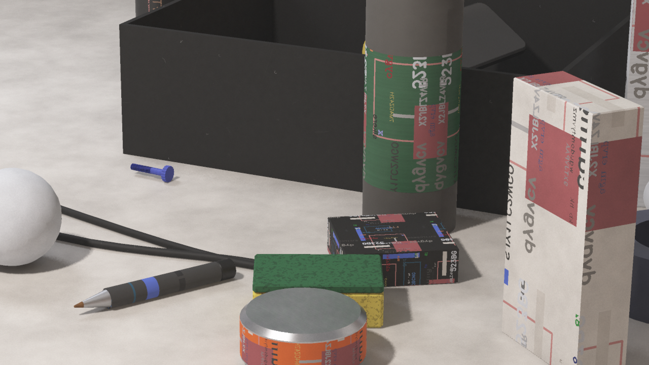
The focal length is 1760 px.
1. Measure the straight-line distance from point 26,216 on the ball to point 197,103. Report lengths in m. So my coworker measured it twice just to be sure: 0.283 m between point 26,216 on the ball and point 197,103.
0.283 m
